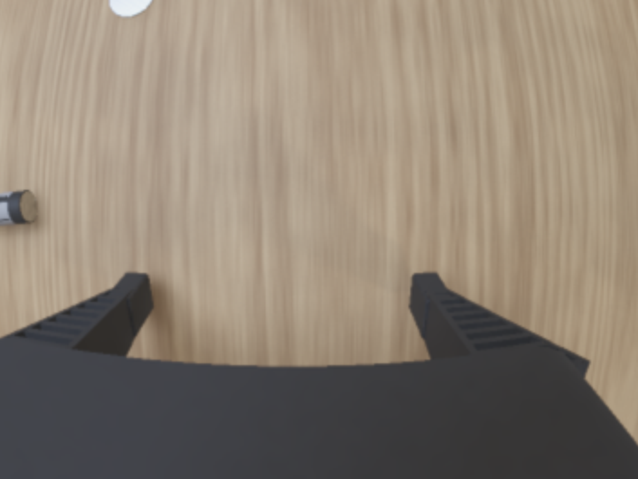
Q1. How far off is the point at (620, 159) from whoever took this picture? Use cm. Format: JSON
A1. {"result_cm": 16.8}

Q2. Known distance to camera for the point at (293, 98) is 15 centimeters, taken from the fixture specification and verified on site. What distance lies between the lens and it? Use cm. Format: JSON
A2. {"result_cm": 15}

